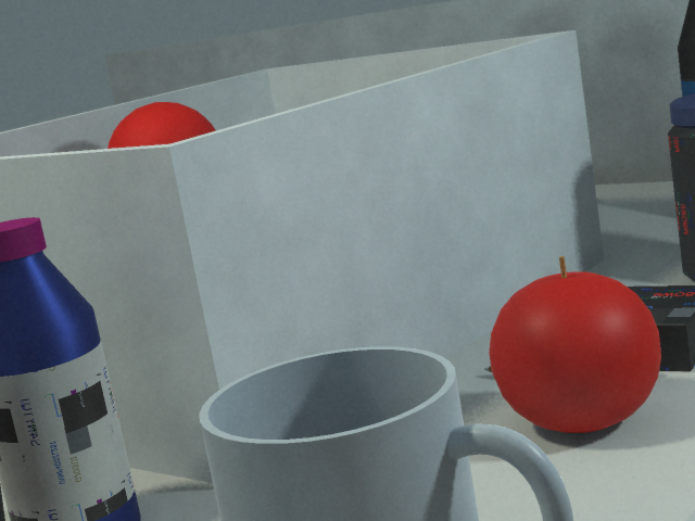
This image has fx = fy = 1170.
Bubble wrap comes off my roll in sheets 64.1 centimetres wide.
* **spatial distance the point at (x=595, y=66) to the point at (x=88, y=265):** 69.4 centimetres
